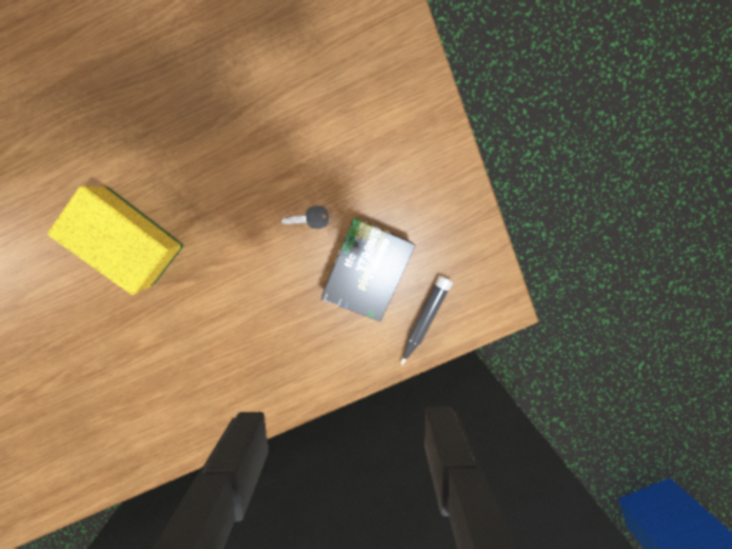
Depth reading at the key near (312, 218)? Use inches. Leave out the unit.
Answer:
14.3
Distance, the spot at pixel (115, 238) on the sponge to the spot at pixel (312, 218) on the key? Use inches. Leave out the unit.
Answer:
7.5
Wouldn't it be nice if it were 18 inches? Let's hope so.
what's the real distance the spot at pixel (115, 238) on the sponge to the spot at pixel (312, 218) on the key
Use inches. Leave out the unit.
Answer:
7.5
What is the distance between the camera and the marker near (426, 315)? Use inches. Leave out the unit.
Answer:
15
